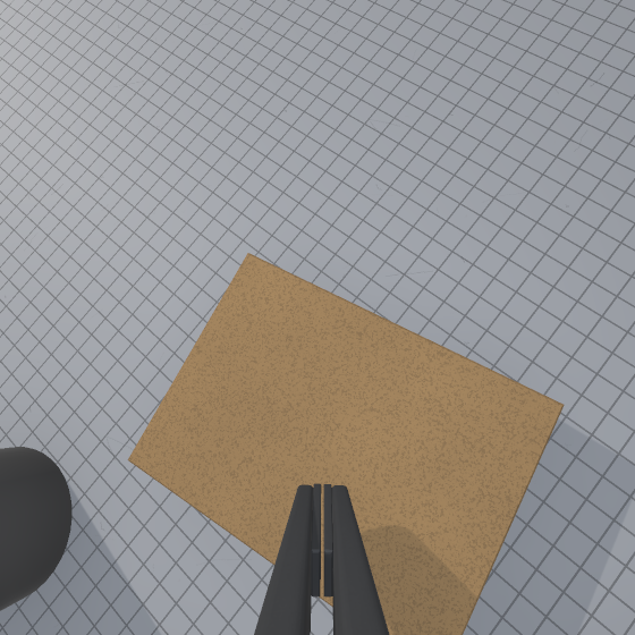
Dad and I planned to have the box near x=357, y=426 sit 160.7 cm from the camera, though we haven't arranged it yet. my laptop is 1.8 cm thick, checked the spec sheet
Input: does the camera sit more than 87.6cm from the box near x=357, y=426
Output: nope
